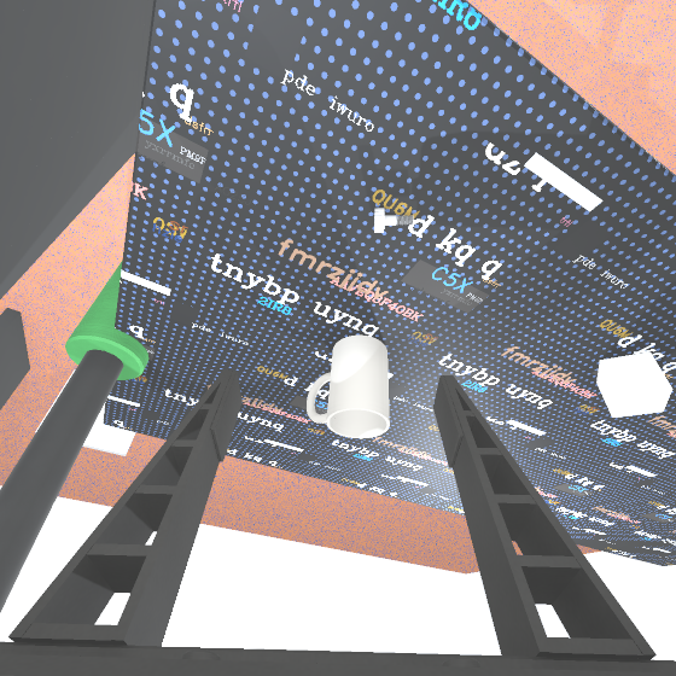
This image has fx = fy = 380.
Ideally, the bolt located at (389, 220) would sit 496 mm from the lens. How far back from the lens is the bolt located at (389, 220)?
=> 304 mm
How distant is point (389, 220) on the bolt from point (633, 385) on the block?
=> 330 mm
